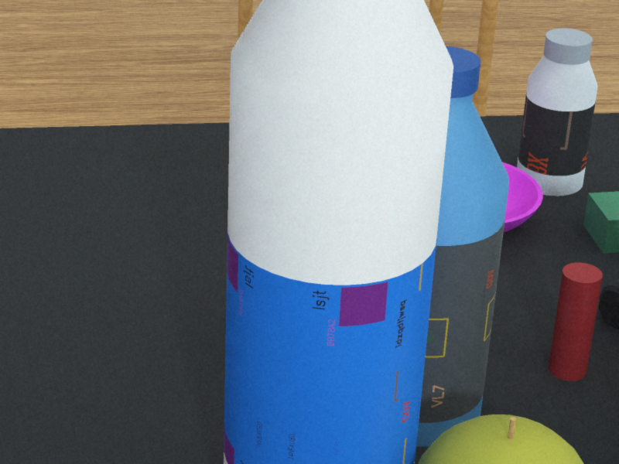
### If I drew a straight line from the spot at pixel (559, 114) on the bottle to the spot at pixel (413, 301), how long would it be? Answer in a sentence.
From the spot at pixel (559, 114) on the bottle to the spot at pixel (413, 301) it is 387 millimeters.

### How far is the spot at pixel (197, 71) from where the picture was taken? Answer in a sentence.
The range from the camera to the spot at pixel (197, 71) is 3026 millimeters.

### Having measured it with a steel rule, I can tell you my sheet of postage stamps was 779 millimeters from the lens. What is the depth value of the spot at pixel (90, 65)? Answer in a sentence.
The spot at pixel (90, 65) has a depth from the camera of 3030 millimeters.

